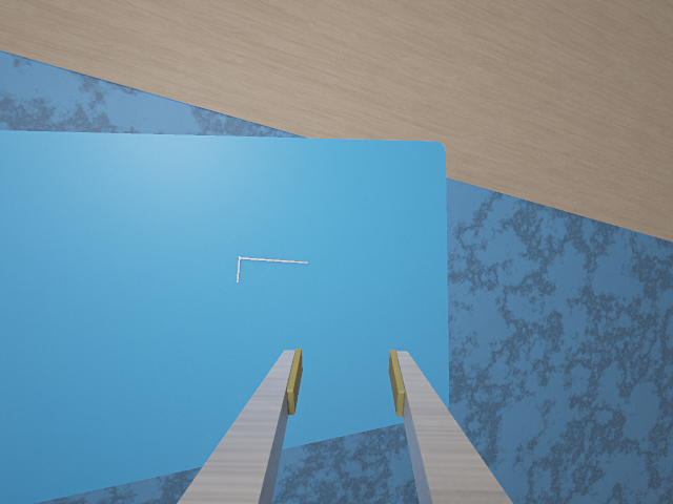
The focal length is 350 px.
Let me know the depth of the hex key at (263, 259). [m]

0.4

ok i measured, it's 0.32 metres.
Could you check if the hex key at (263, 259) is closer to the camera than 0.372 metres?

yes

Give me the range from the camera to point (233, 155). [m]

0.308

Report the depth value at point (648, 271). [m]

0.464

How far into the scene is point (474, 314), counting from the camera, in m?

0.393

